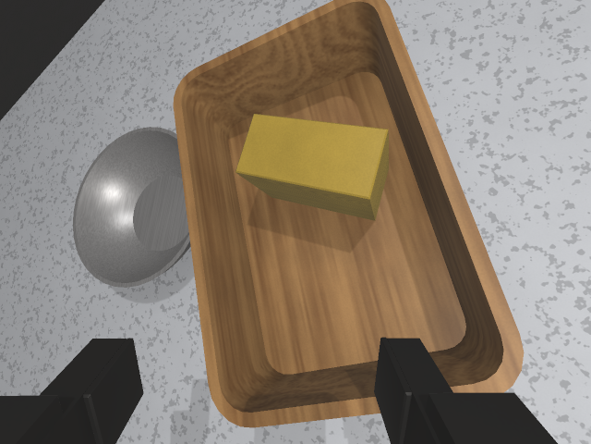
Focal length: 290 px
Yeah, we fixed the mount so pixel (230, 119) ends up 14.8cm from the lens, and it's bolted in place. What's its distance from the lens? 14.8cm
